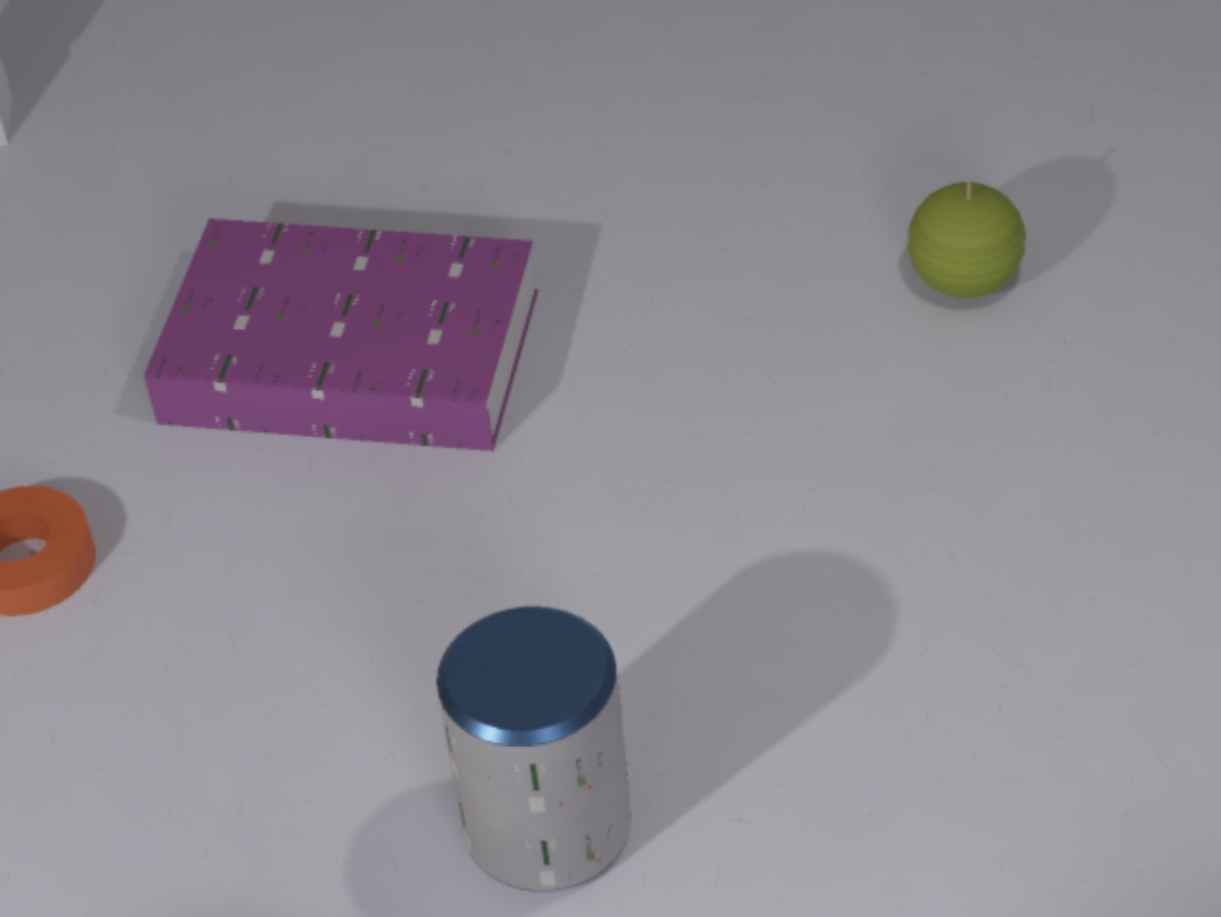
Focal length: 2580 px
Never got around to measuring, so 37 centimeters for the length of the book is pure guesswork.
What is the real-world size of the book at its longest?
Probably 18 centimeters.

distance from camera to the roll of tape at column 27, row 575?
I'd estimate 123 centimeters.

